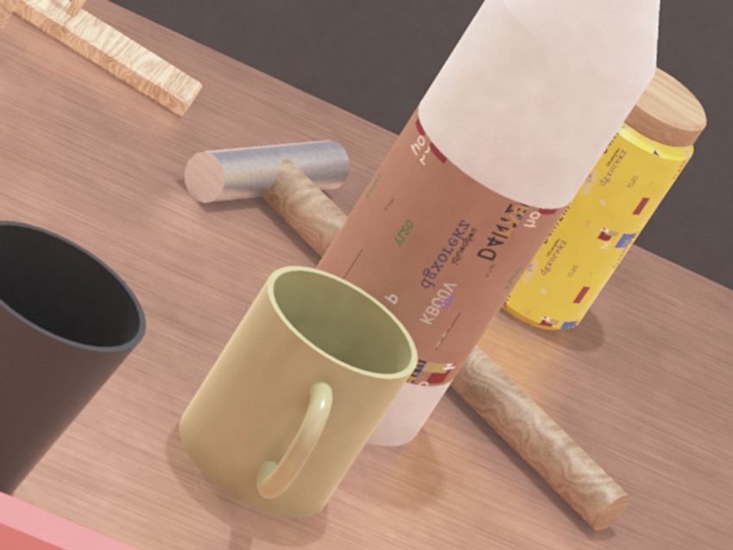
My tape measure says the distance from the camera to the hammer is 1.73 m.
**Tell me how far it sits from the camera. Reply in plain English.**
It's 1.73 m away.

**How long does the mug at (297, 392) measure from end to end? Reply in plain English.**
0.1 m end to end.

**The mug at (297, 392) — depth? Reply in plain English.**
1.56 m.

